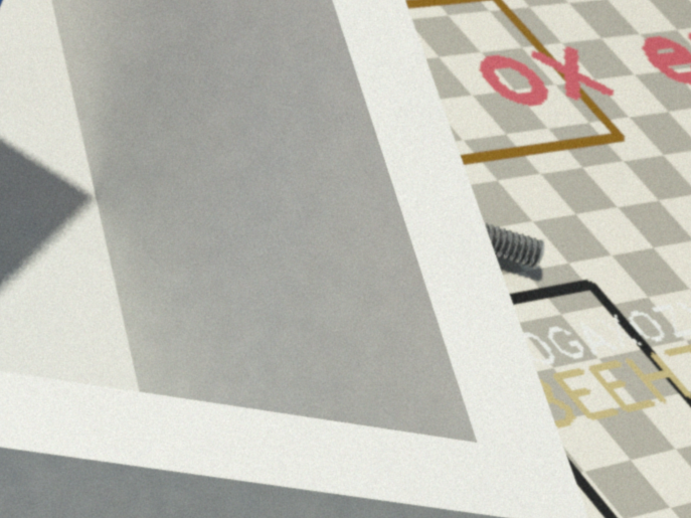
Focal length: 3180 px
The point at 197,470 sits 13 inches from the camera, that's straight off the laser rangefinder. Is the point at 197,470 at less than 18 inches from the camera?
Yes

